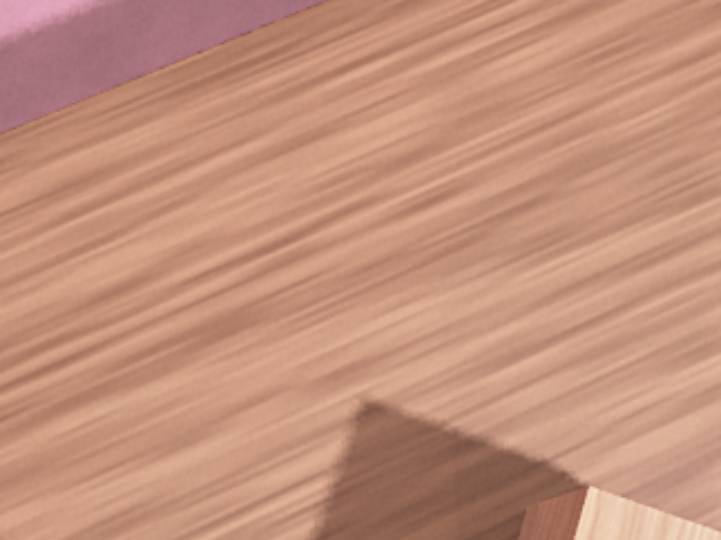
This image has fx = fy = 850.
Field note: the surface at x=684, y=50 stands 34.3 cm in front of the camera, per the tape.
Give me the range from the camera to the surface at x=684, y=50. 34.3 cm.
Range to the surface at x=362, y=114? Approximately 32.7 cm.
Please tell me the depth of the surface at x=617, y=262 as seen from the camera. Approximately 31.2 cm.
